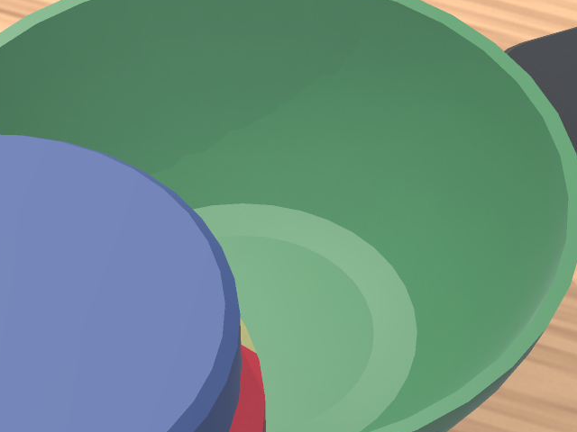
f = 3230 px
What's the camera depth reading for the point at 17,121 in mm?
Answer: ~611 mm
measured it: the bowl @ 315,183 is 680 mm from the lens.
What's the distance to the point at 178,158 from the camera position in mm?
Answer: ~681 mm
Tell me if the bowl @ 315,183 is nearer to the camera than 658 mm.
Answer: No
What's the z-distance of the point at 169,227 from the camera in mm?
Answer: ~495 mm
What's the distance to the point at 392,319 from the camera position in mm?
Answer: ~659 mm
